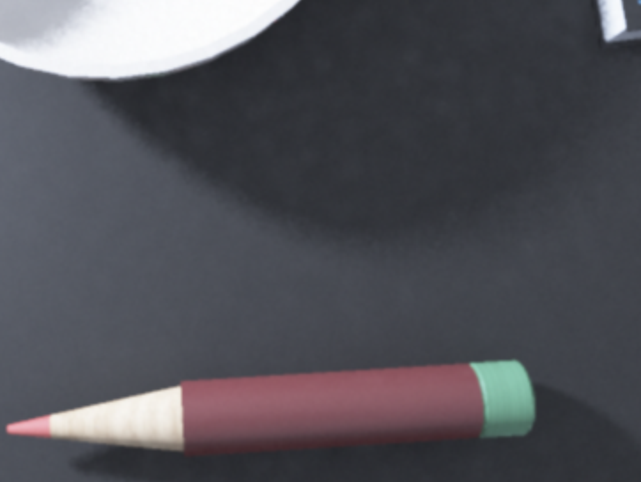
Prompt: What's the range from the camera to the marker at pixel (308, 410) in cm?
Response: 21.6 cm

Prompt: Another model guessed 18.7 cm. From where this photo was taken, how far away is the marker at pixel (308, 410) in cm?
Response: 21.6 cm

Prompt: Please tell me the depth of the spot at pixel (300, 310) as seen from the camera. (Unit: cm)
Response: 23.7 cm

